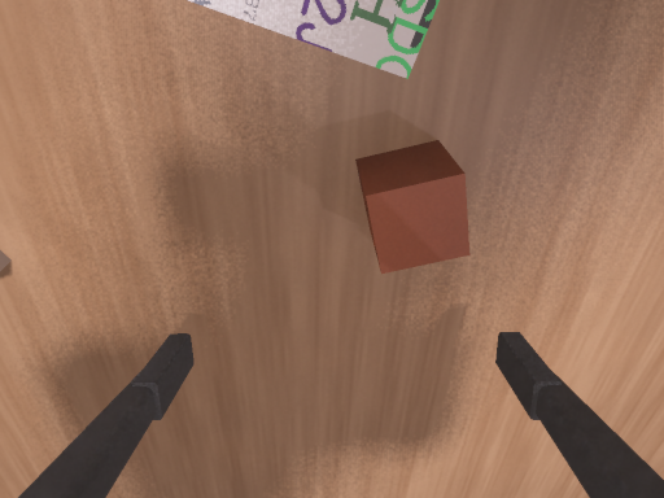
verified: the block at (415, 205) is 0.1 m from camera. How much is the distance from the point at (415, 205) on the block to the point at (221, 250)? approx. 0.061 m
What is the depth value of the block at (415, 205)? 0.1 m
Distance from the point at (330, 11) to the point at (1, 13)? approx. 0.071 m
